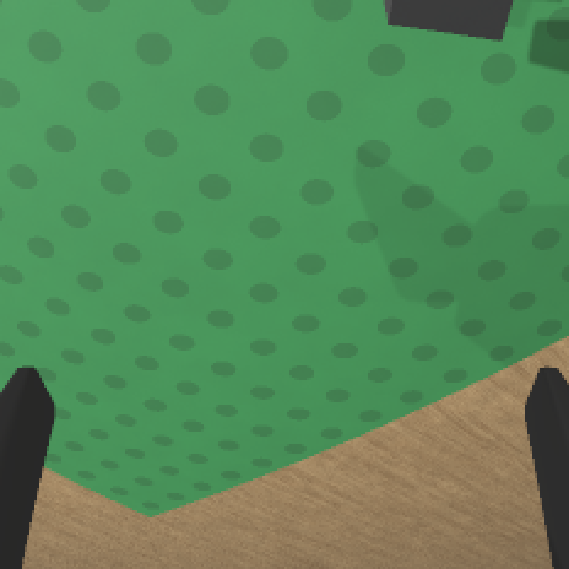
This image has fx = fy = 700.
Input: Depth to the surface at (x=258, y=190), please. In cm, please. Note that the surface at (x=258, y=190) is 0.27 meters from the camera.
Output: 27
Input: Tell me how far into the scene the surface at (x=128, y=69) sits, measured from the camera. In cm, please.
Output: 23.2
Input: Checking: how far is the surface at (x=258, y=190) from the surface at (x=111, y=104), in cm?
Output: 6.6
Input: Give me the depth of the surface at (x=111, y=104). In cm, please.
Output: 24.3
